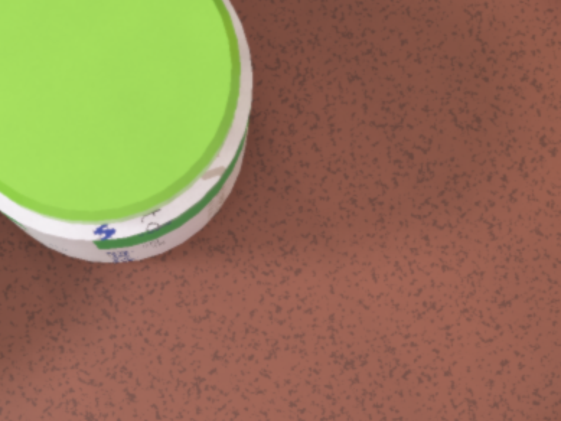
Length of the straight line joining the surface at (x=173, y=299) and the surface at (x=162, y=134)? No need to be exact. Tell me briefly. Somewhere around 0.12 meters.
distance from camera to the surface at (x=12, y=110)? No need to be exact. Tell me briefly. Roughly 0.47 meters.
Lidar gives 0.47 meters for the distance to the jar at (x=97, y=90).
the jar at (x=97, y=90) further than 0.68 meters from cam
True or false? False.
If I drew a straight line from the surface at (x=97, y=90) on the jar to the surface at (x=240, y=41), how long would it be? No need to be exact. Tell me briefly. 0.04 meters
